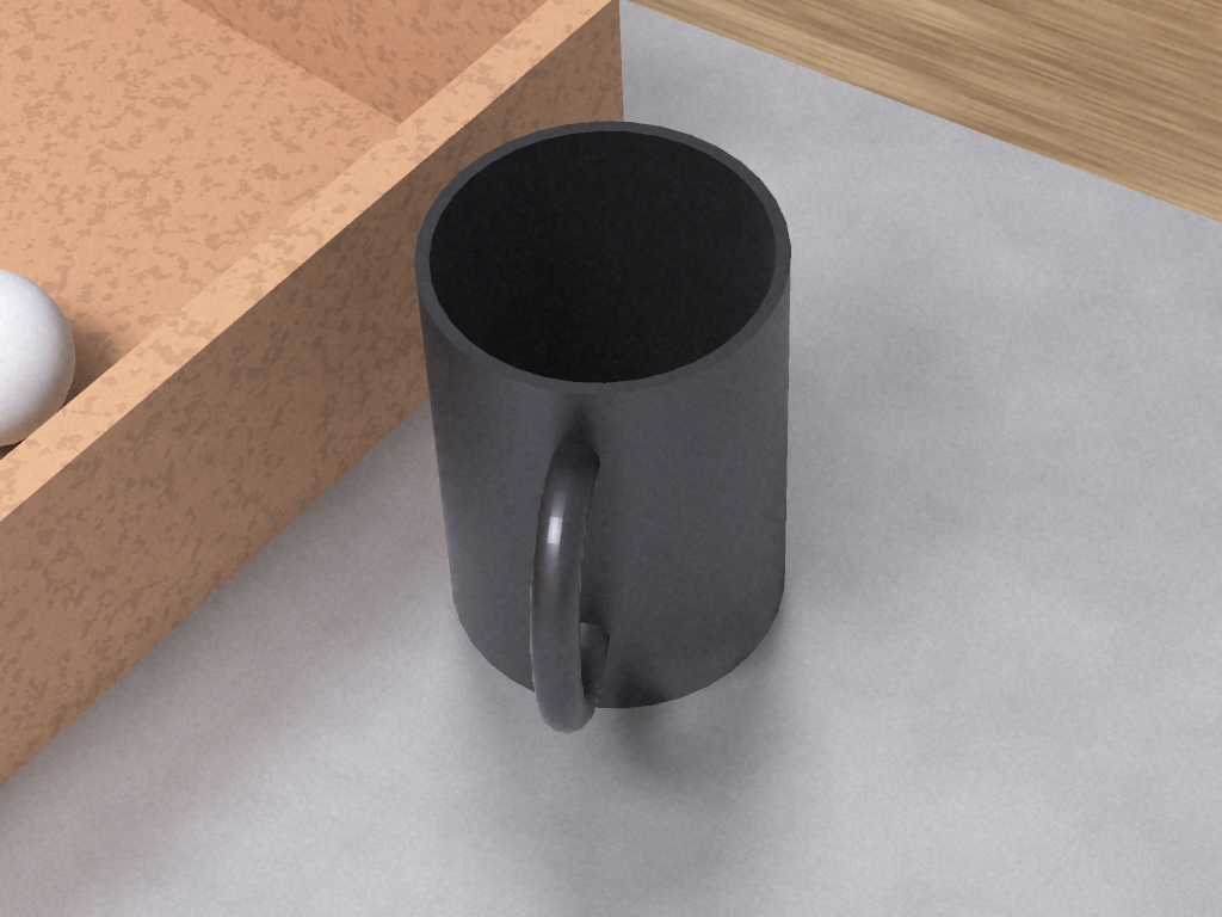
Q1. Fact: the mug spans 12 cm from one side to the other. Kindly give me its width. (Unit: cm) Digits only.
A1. 12

